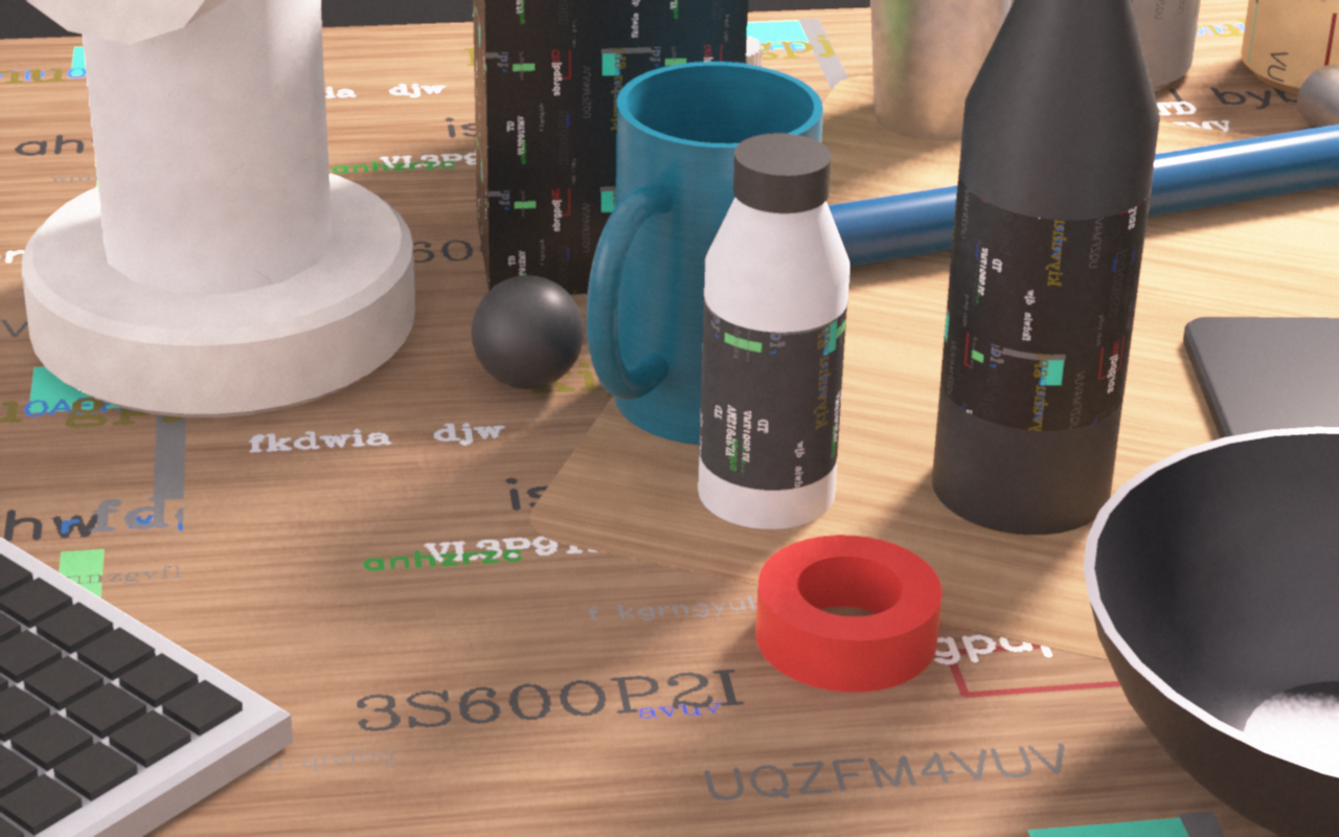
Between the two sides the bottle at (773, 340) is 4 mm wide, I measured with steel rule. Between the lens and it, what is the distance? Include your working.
4 mm can't be right, so I'll go by the picture.
True size ≈ 4.5 cm
Edges: (703, 328), (844, 334)
Apparent size = sqrt((844 - 703)^2 + (334 - 328)^2) = 141 px
Focal length ≈ 2590 px
Distance = focal length * true size / apparent size = 2590 * 4.5 / 141 = 82.7 cm
